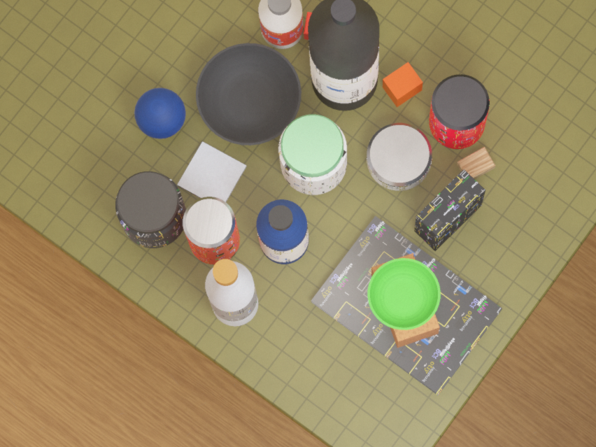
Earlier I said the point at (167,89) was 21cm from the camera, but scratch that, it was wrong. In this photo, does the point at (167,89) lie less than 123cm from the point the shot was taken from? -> No
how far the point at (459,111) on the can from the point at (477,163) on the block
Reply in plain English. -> I'd say 11cm.
